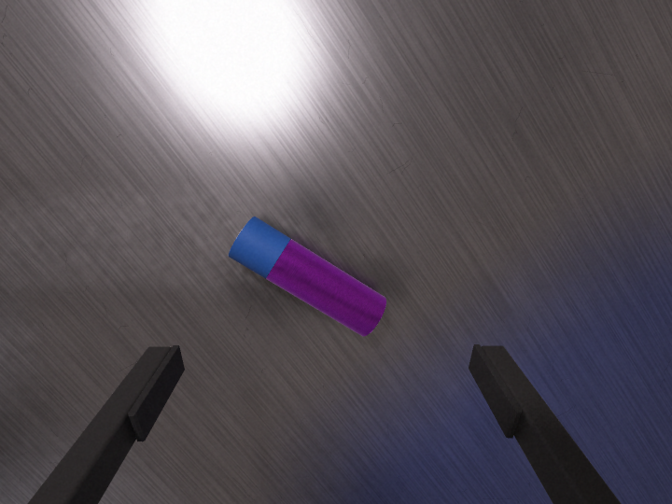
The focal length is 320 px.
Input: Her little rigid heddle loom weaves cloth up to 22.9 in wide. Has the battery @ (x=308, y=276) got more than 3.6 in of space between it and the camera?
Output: Yes.
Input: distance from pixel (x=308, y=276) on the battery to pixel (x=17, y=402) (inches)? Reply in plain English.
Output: 6.1 in
